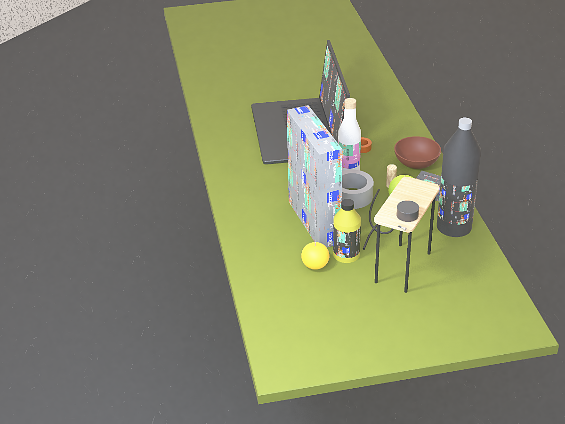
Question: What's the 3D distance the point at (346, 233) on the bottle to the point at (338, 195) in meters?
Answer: 0.09 metres

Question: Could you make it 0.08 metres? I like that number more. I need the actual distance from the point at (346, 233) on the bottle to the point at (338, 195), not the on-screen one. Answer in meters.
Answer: 0.09 metres

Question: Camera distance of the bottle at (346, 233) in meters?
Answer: 2.29 metres

